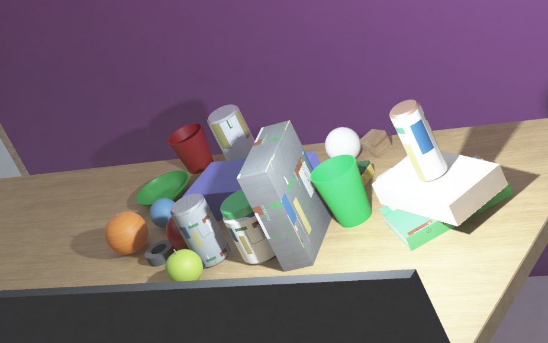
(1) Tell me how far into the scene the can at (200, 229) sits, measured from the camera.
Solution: ~9.9 ft
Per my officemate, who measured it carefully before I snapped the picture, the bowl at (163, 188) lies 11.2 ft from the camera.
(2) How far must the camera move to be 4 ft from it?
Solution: 7.2 ft
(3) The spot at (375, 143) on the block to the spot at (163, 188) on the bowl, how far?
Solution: ~1.6 ft
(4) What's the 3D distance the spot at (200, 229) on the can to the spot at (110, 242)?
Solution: ~0.9 ft
